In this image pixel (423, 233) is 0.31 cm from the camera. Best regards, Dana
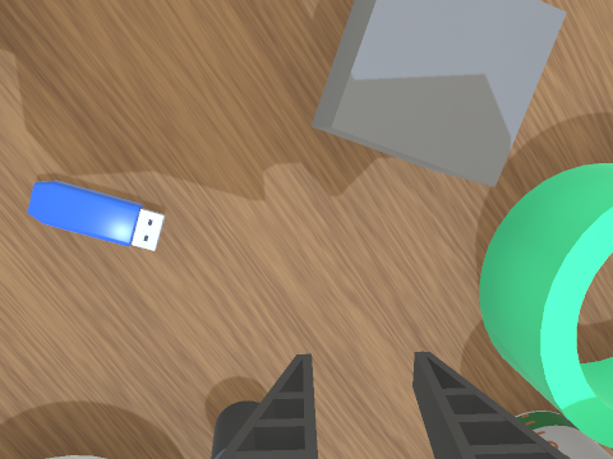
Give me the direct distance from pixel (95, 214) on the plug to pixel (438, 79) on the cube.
approximately 12.7 cm

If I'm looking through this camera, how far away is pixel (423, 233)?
0.31 cm can't be right. It looks like about 21.3 cm.

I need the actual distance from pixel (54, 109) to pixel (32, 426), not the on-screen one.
approximately 12.7 cm

